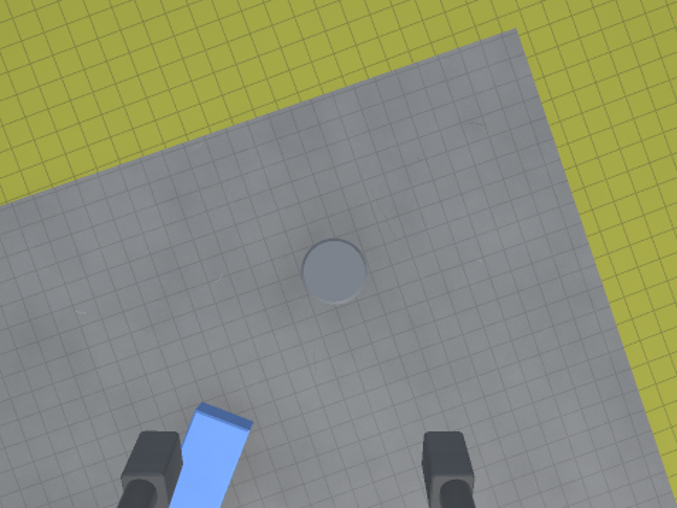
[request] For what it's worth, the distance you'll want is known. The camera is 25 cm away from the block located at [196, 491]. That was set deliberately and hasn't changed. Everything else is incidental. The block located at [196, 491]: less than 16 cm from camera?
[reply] no
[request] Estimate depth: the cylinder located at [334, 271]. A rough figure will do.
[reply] roughly 21 cm
